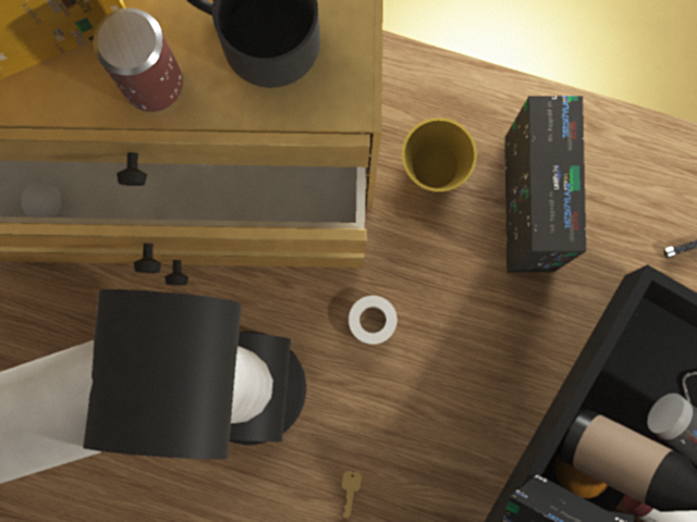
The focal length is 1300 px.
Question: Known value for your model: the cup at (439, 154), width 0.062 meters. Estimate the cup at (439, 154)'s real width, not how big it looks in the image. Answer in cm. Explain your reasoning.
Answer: True size = 6.2 cm (as stated)
No estimate is needed, so the answer is 6.2 cm.
